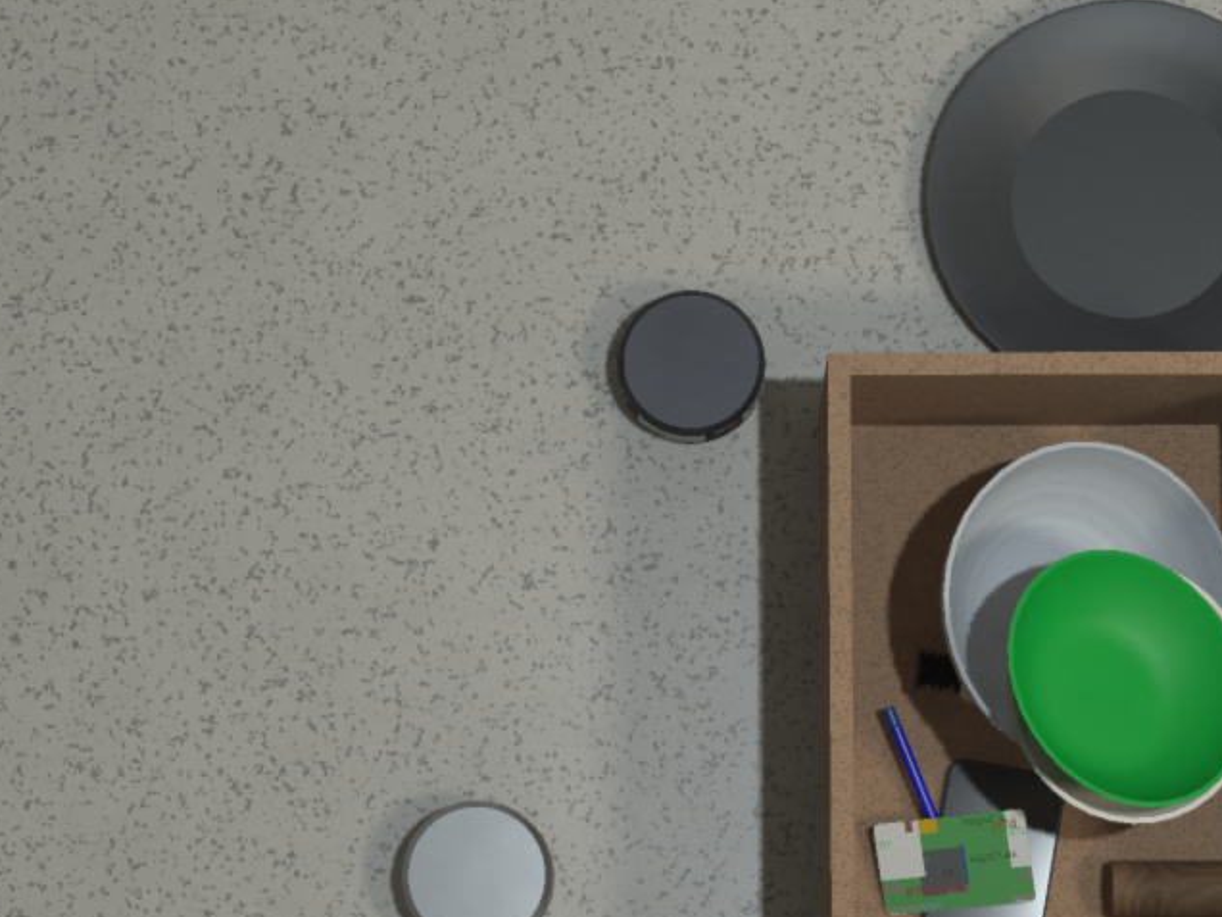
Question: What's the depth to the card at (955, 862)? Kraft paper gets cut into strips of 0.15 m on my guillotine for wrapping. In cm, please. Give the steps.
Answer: Real size ≈ 8.5 cm
Endpoints: (880, 870), (1029, 854)
Apparent size = √((1029 - 880)² + (870 - 854)²) = 150 px
Focal length ≈ 3710 px
Depth = focal length × real size / apparent size = 3710 × 8.5 / 150 = 210.2 cm
